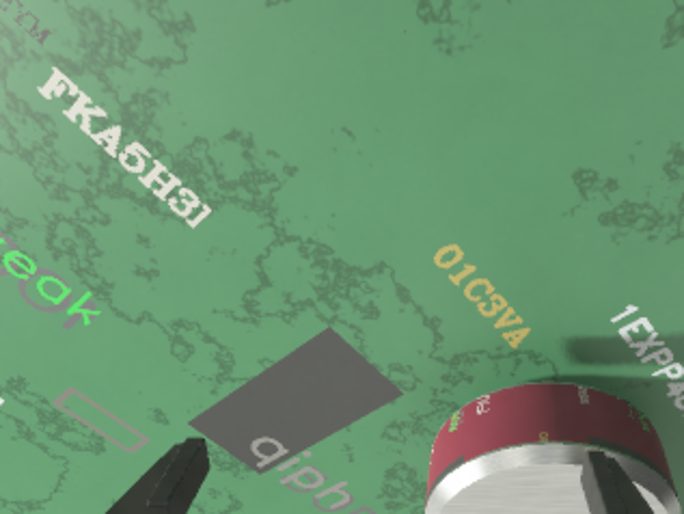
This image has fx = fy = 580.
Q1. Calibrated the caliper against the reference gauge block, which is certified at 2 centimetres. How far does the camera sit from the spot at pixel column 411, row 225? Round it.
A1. The depth at the spot at pixel column 411, row 225 is 17 centimetres.

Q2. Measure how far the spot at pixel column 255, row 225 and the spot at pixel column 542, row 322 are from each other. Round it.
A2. Between the spot at pixel column 255, row 225 and the spot at pixel column 542, row 322, the distance is 9 centimetres.

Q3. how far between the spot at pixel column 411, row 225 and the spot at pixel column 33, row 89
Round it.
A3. The vector from the spot at pixel column 411, row 225 to the spot at pixel column 33, row 89 has a length of 10 centimetres.

